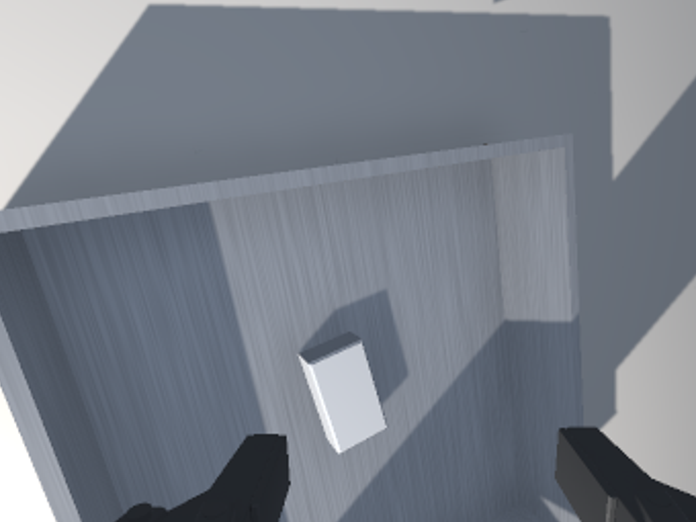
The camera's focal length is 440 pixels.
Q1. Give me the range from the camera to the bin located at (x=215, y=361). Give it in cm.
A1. Around 24.8 centimeters.

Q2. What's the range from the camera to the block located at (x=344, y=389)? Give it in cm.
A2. 25.5 centimeters.

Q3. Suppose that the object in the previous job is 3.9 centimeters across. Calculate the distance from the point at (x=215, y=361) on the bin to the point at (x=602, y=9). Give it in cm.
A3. Looks like 37.5 centimeters.

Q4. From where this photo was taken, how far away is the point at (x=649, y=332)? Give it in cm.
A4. 40.4 centimeters from the camera.

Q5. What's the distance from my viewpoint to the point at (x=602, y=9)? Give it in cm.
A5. 33.6 centimeters or so.

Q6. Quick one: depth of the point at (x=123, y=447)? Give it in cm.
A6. Around 23.4 centimeters.

